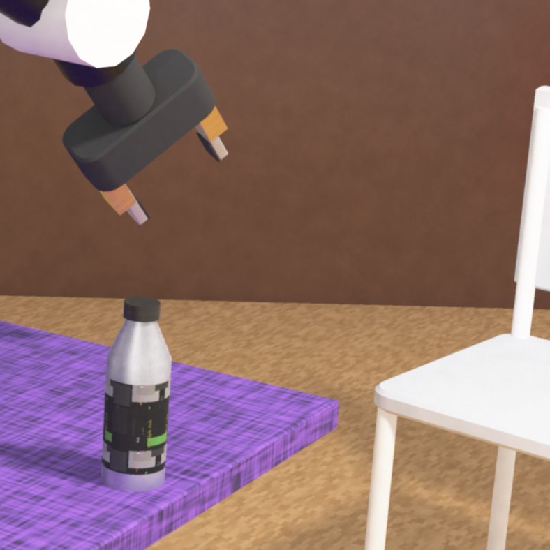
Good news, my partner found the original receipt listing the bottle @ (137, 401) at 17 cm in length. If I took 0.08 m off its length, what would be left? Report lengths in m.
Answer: 0.09
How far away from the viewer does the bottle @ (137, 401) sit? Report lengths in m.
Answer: 1.49
